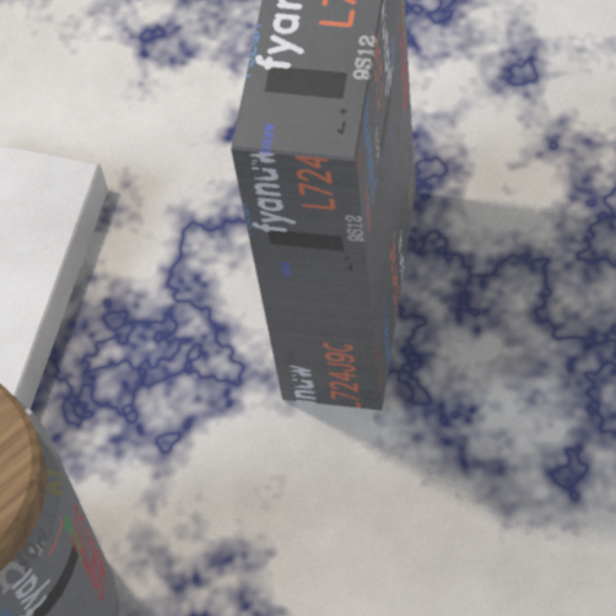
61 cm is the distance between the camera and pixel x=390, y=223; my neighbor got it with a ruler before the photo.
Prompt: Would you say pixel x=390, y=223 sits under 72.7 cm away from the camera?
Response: yes

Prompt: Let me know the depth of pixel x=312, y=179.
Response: 52.1 cm

